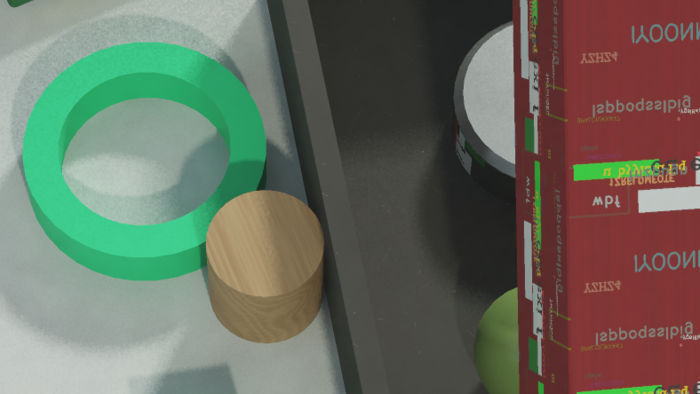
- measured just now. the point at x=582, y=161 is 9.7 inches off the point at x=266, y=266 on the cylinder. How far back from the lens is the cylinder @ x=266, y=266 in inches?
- Approximately 61.9 inches.
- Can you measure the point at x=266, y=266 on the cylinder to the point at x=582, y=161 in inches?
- 9.7 inches.
